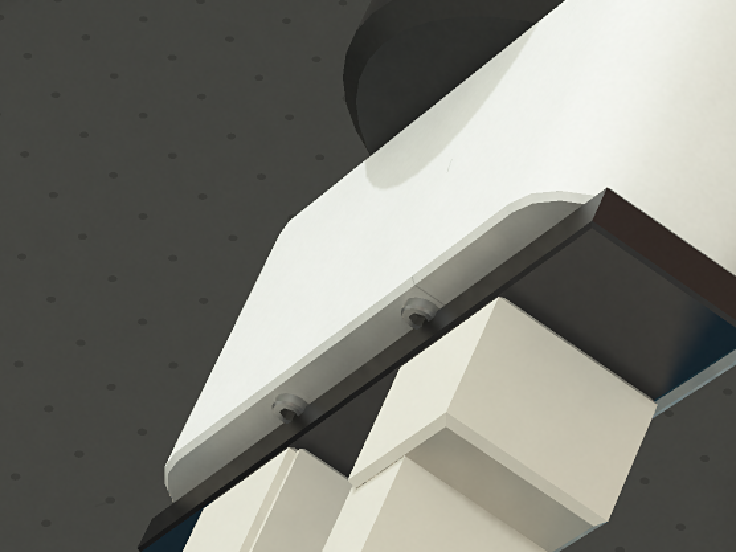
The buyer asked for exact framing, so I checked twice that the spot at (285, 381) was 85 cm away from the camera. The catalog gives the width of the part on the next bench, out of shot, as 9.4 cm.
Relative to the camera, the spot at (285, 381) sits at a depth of 85 cm.
